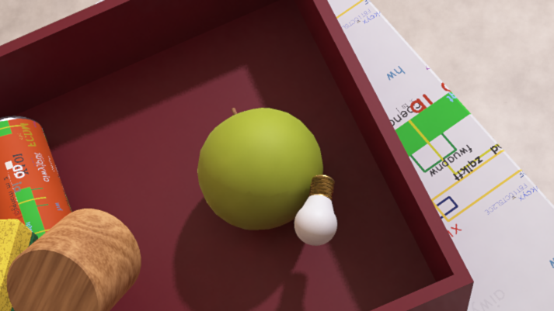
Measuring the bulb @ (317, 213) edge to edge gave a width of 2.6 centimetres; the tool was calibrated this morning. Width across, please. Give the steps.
Real span ≈ 2.6 cm (as stated)
There's nothing to calculate: the width is 2.6 cm.
